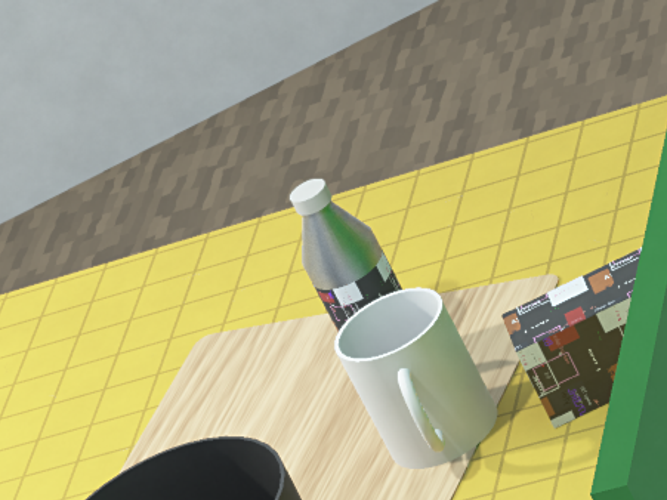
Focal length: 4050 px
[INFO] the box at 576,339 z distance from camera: 303 centimetres
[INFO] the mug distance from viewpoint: 305 centimetres
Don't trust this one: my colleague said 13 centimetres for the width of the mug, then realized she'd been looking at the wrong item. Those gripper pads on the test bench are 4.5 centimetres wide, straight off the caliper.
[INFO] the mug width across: 9 centimetres
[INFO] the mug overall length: 14 centimetres
